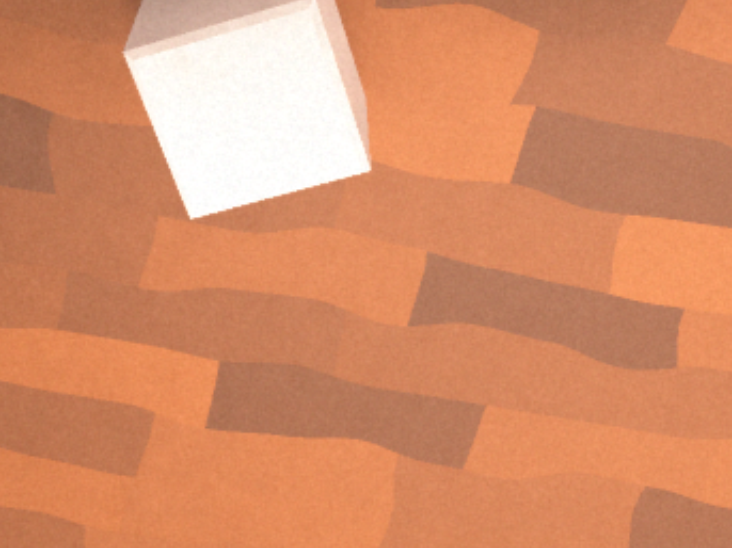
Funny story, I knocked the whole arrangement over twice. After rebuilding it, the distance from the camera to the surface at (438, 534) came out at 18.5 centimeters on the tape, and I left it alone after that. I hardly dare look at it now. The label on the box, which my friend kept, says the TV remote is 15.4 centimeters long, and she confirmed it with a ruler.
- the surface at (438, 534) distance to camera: 18.5 centimeters
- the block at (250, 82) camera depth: 12.6 centimeters
